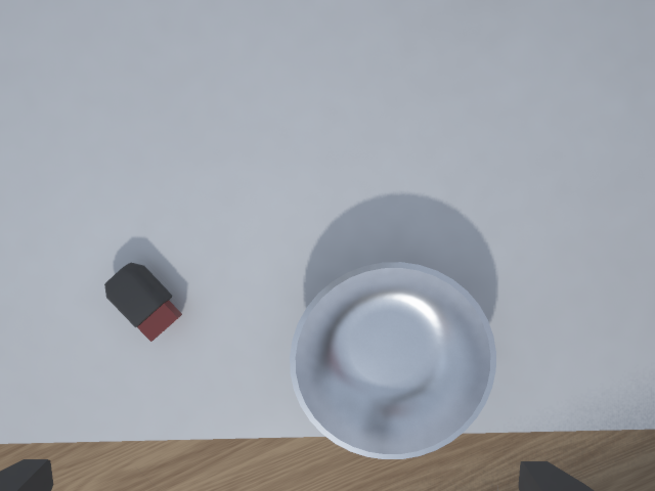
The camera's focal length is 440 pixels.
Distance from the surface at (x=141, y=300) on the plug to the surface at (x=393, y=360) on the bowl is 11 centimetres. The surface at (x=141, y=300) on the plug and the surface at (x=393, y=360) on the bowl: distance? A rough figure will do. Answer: 11 centimetres.
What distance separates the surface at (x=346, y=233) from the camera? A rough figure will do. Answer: 19 centimetres.
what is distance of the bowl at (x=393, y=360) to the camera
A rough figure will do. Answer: 19 centimetres.
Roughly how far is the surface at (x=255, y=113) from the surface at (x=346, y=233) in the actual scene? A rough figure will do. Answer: 6 centimetres.
